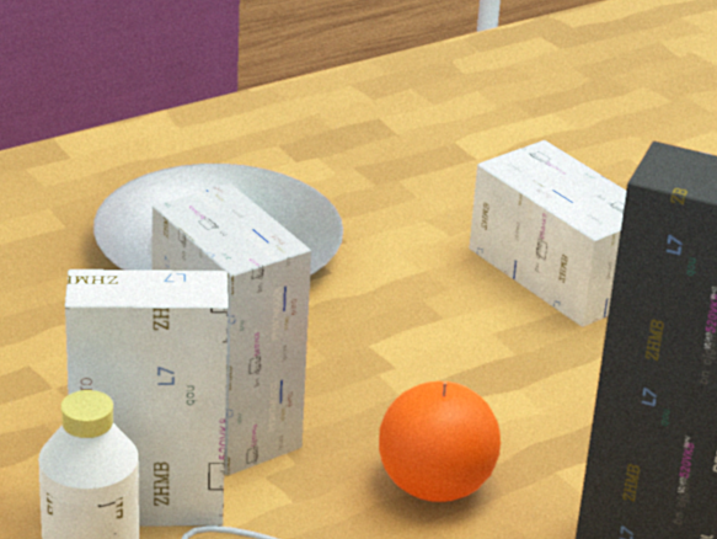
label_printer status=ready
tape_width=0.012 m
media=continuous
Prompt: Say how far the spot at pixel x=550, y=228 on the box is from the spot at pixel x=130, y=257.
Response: Straight line: 0.317 m.

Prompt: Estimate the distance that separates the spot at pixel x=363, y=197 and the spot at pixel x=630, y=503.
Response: roughly 0.482 m

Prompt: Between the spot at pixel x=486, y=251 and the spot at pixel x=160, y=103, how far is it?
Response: approx 1.737 m

